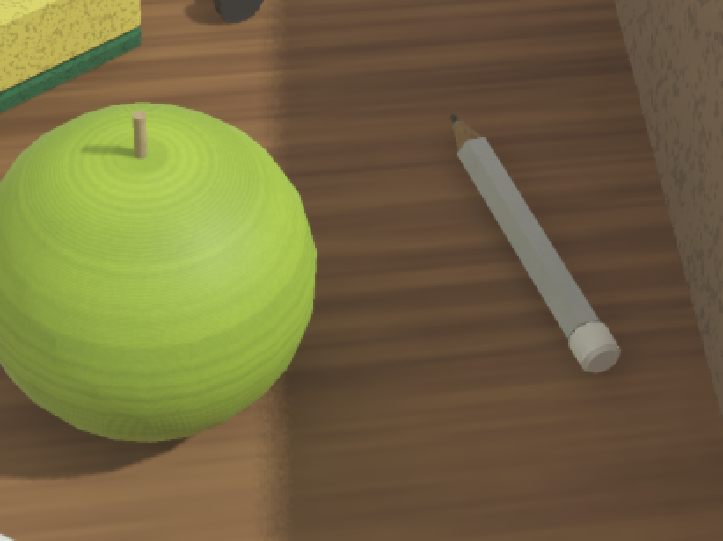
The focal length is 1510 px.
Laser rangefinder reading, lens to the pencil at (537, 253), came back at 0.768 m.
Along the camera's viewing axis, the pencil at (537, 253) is 0.768 m out.
